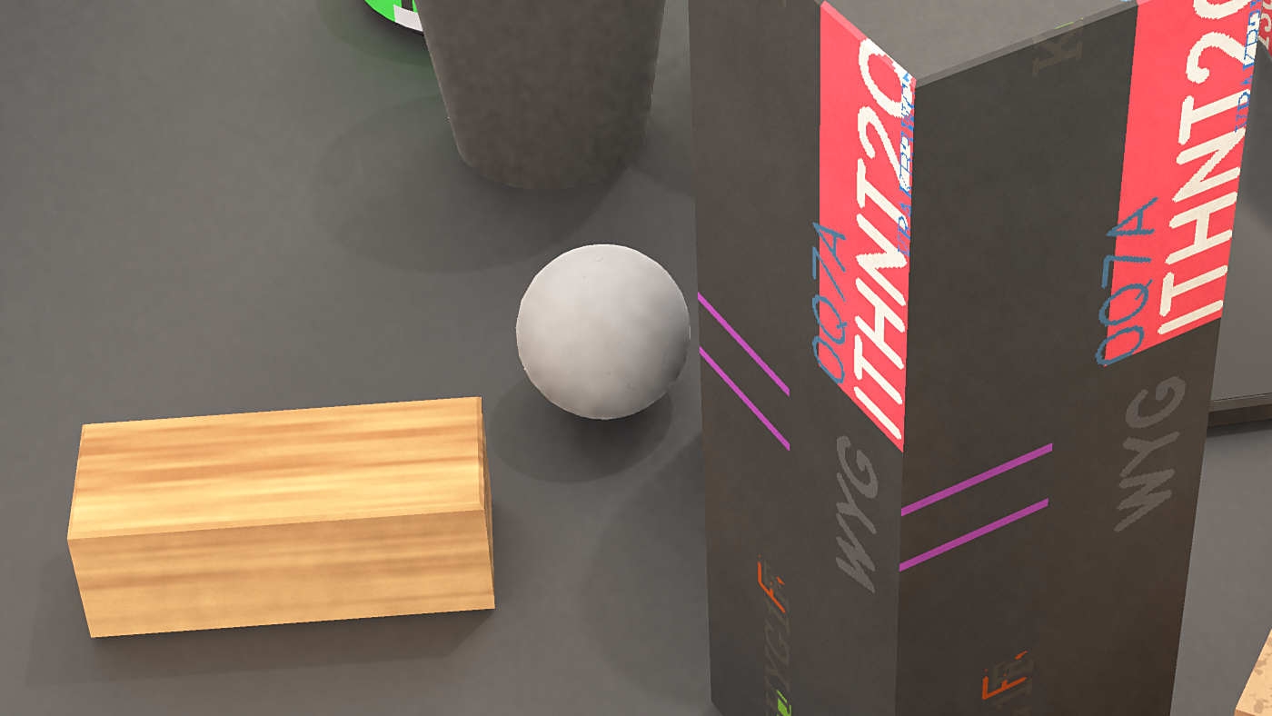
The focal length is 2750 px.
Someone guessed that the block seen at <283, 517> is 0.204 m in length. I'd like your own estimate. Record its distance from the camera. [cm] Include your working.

Actual size ≈ 9.4 cm
Edge pixels: (68, 532), (491, 502)
Size in the image = √((491 − 68)² + (532 − 502)²) = 424 px
Depth = focal length × actual size ÷ size in the image = 2750 × 9.4 ÷ 424 = 61.0 cm
